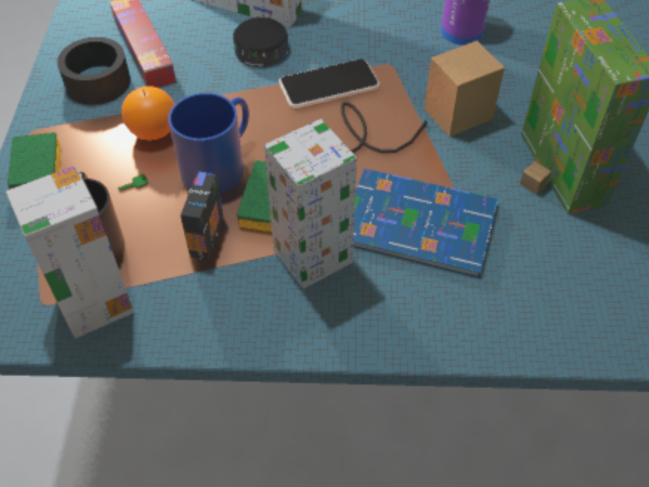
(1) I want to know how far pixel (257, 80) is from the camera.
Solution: 121.2 cm
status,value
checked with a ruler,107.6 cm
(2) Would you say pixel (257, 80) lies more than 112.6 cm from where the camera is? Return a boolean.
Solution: False
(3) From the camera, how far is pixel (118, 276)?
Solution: 79.7 cm
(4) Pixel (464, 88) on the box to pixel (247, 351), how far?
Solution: 40.7 cm
